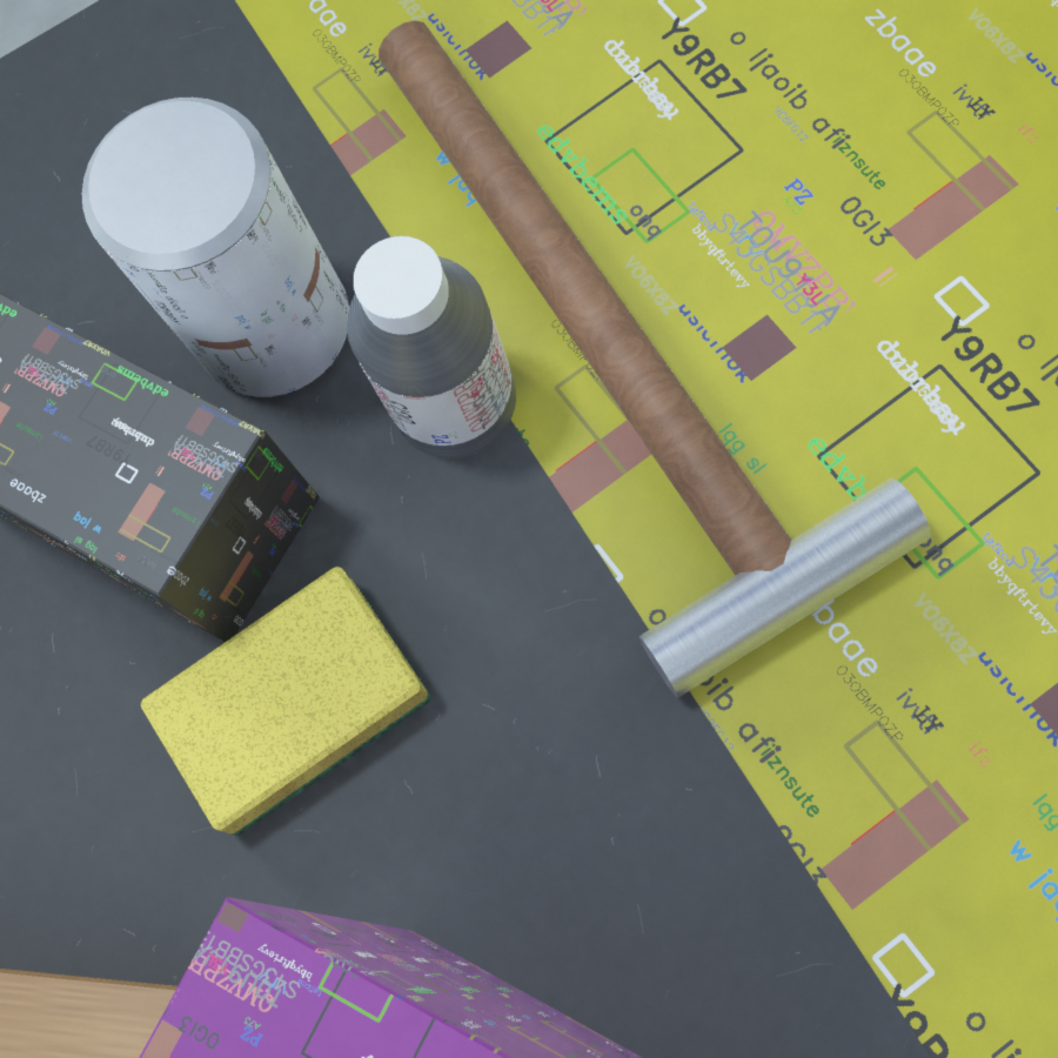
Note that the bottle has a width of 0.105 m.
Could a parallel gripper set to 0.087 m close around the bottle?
No.
